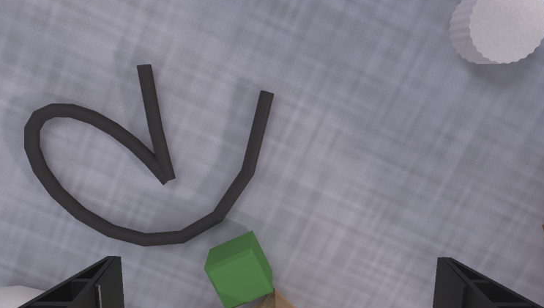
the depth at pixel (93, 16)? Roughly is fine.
16 cm.
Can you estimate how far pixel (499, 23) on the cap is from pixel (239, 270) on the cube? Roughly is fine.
13 cm.
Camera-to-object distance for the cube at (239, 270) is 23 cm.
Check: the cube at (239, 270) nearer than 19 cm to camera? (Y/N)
N.
